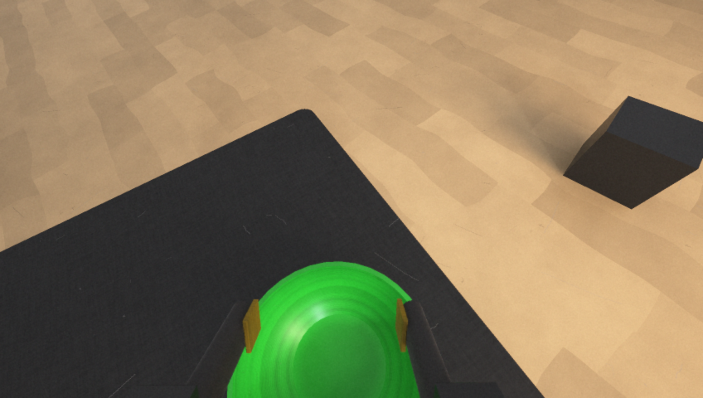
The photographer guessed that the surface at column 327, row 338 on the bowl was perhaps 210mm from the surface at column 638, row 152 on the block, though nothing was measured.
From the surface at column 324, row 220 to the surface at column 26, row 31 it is 674mm.
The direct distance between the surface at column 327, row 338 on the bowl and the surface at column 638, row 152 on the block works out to 258mm.
